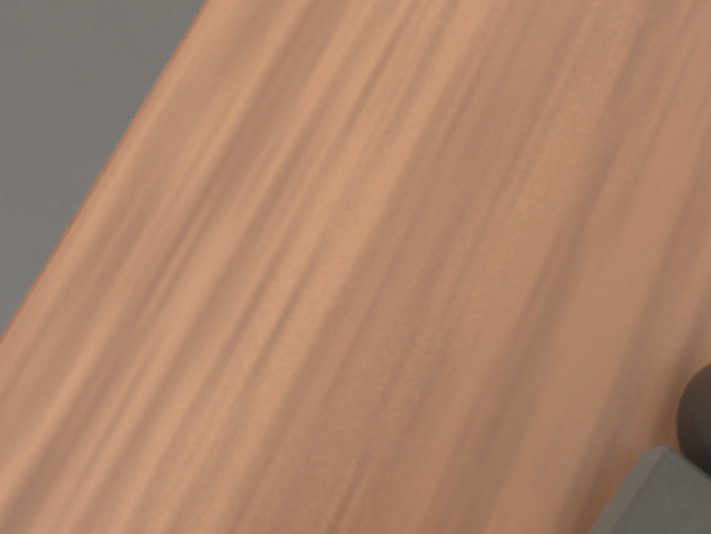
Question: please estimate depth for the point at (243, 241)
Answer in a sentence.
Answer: In camera coordinates, the point at (243, 241) has a depth of 8.4 in.

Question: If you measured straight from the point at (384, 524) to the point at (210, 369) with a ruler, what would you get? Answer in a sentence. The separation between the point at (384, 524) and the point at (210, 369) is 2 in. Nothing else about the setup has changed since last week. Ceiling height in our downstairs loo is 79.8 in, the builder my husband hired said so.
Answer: A string stretched from the point at (384, 524) to the point at (210, 369) would measure 2 in.

